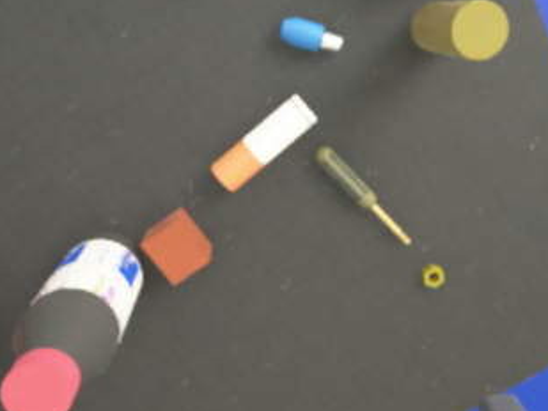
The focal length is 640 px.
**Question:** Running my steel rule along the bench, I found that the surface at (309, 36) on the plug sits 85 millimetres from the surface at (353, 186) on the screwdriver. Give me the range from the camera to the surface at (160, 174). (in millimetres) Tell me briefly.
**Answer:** The camera is 352 millimetres from the surface at (160, 174).

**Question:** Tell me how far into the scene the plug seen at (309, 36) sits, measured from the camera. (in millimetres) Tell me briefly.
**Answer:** The camera is 320 millimetres from the plug seen at (309, 36).

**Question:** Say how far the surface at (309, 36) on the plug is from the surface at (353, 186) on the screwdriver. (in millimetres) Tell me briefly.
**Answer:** Straight line: 85 millimetres.

